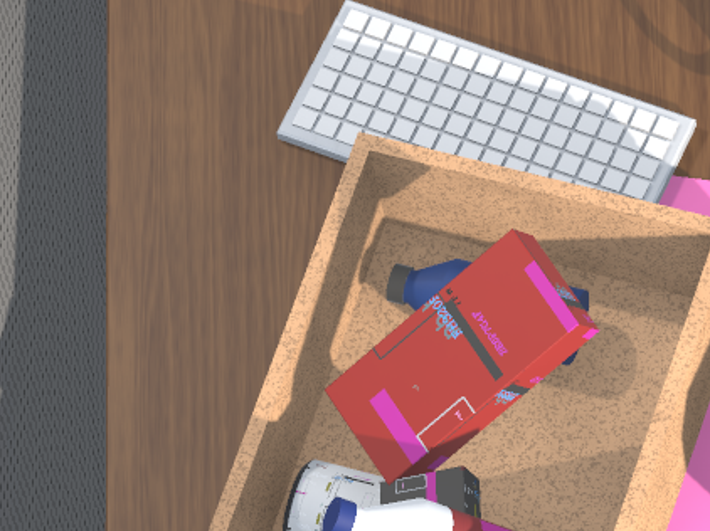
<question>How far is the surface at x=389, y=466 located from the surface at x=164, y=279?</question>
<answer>1 ft.</answer>
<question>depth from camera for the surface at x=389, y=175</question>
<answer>13.8 ft.</answer>
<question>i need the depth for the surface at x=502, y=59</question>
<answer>14.2 ft.</answer>
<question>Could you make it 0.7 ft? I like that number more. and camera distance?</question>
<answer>14.2 ft.</answer>
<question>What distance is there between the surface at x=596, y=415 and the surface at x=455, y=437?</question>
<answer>0.6 ft.</answer>
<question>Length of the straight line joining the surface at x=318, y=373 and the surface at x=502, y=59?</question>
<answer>1 ft.</answer>
